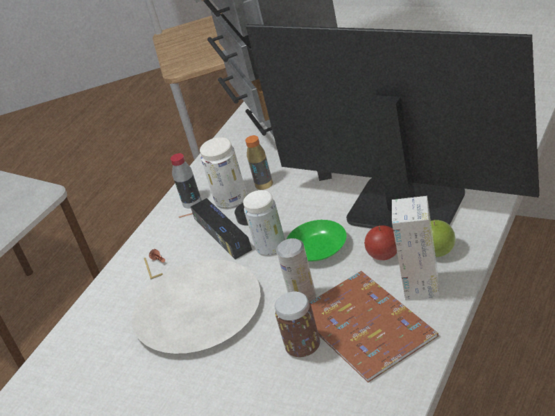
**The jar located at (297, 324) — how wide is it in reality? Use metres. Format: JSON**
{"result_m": 0.06}

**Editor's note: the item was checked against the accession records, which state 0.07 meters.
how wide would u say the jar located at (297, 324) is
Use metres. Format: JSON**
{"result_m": 0.07}

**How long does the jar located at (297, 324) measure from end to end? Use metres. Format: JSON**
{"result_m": 0.13}

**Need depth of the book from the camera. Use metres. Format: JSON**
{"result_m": 1.83}

